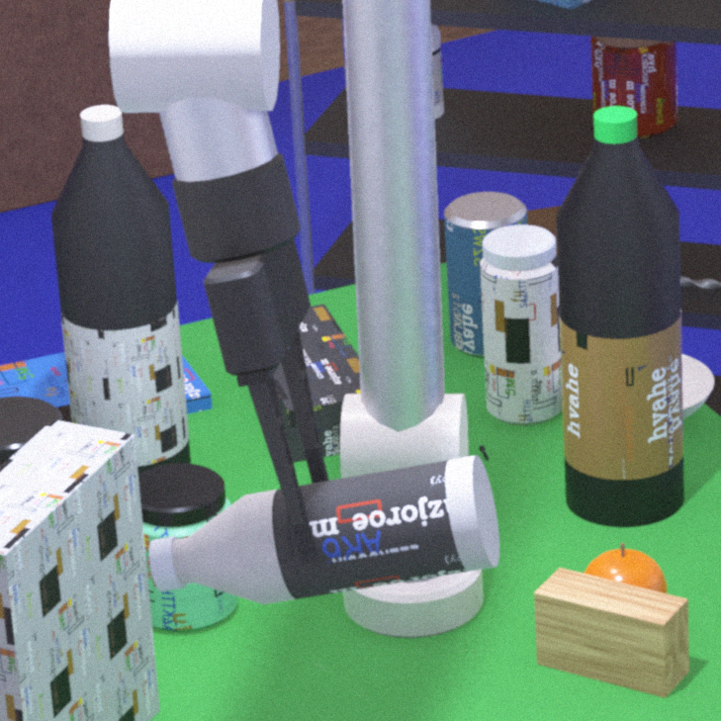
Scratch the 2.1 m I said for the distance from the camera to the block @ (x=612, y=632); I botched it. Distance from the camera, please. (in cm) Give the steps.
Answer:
Real size ≈ 6.8 cm
Edge pixels: (600, 679), (623, 583)
Apparent size = √((623 - 600)² + (679 - 583)²) = 99 px
Focal length ≈ 3460 px
Distance = focal length × real size / apparent size = 3460 × 6.8 / 99 = 237.7 cm
